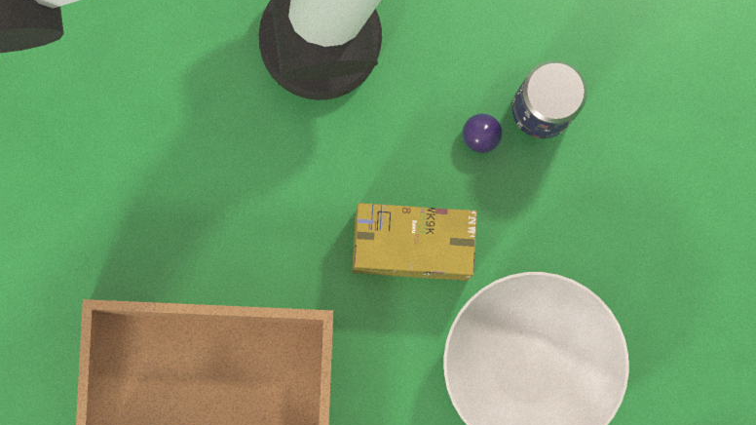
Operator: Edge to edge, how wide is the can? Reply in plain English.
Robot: Around 0.06 meters across.
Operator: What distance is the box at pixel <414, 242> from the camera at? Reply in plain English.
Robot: It's roughly 2.51 meters from the lens.
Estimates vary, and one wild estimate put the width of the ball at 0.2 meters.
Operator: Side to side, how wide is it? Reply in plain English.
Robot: Looks like 0.04 meters.
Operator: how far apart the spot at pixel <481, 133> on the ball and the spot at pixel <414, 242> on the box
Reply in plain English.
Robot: approx 0.14 meters
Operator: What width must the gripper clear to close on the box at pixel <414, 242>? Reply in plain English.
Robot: Around 0.07 meters across.
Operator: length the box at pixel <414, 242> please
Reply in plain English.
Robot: 0.13 meters.
